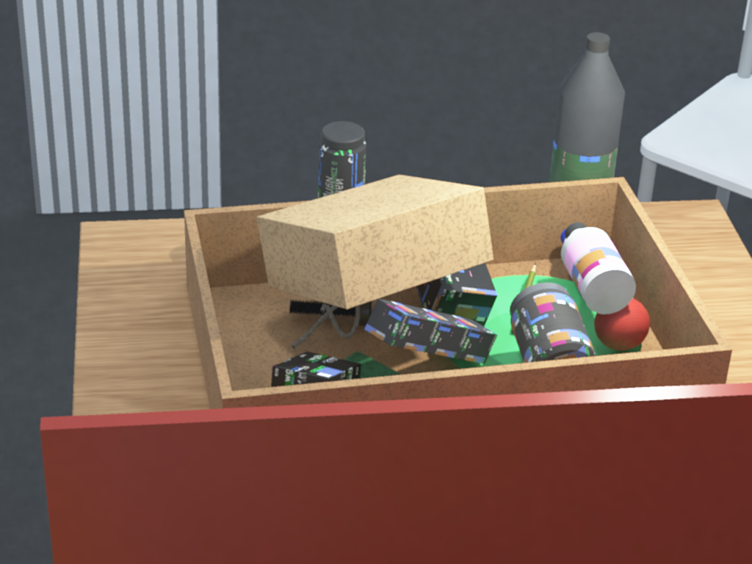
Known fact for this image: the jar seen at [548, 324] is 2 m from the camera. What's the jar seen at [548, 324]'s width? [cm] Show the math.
Depth ≈ 200.0 cm (your figure)
Edges: (515, 337), (580, 314)
Size in pixels = √((580 − 515)² + (337 − 314)²) = 69 px
Focal length ≈ 1660 px
Physical size = depth × size in pixels / focal length = 200.0 × 69 / 1660 = 8.3 cm
